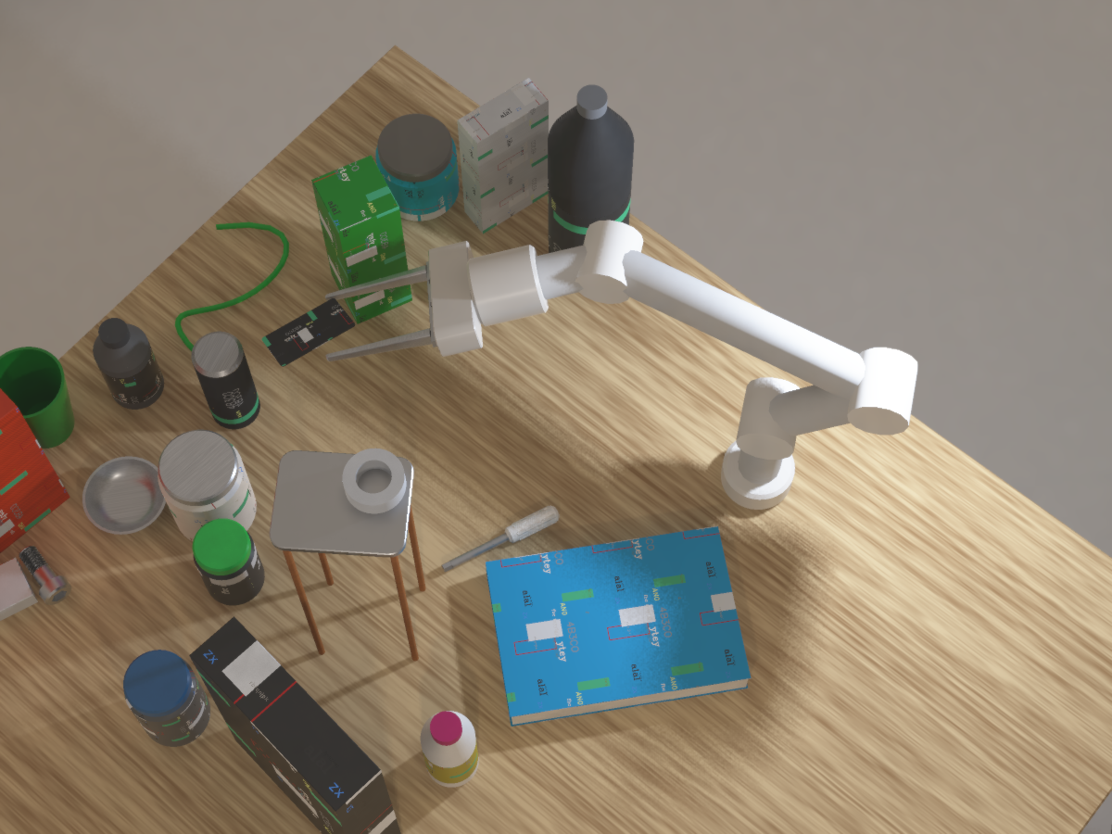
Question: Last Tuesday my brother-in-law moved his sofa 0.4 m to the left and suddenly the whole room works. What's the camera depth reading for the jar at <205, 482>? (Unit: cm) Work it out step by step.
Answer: Actual size ~ 8.3 cm
Endpoints: (165, 499), (244, 471)
Size in the image = sqrt((244 - 165)**2 + (499 - 471)**2) = 84 px
Focal length ~ 1930 px
Distance = focal length * actual size / size in the image = 1930 * 8.3 / 84 = 190.7 cm
